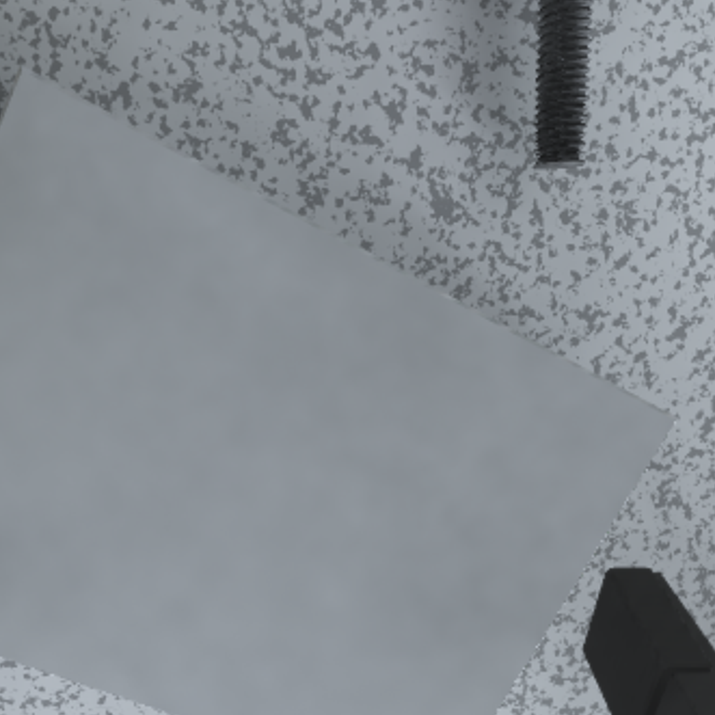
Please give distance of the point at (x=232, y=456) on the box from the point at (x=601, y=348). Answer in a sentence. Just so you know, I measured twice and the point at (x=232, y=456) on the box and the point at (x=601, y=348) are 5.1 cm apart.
From the point at (x=232, y=456) on the box to the point at (x=601, y=348) it is 5.1 cm.

